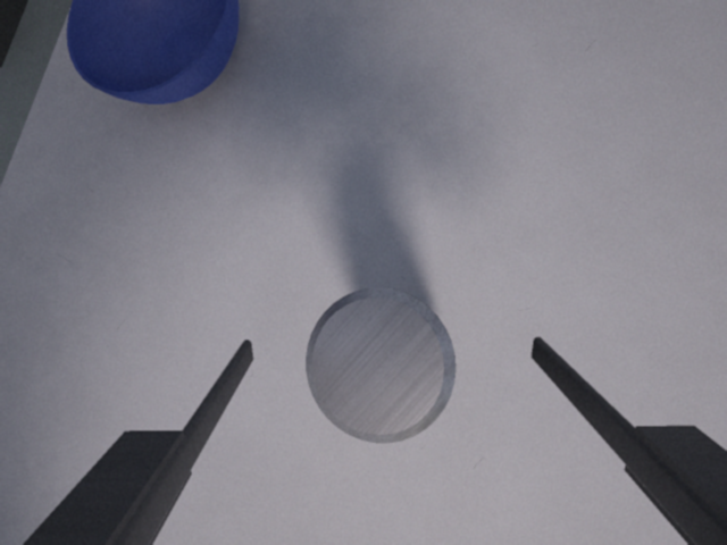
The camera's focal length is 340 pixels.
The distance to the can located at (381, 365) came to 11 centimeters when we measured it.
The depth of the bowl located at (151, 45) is 30.8 centimeters.
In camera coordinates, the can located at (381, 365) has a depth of 11 centimeters.
